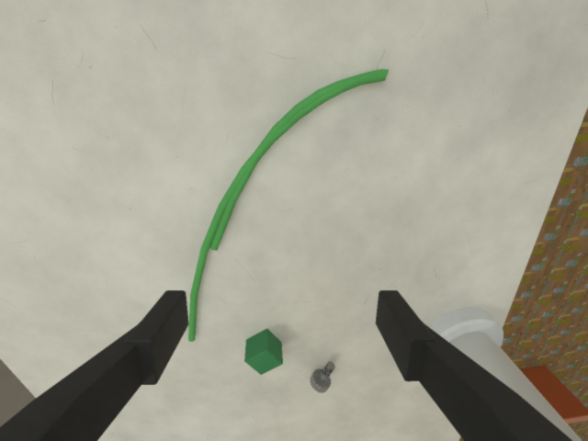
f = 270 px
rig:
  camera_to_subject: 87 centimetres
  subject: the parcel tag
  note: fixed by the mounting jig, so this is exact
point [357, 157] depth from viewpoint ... 22 centimetres
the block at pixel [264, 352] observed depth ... 27 centimetres
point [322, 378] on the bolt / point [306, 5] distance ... 35 centimetres
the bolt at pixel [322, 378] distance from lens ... 32 centimetres
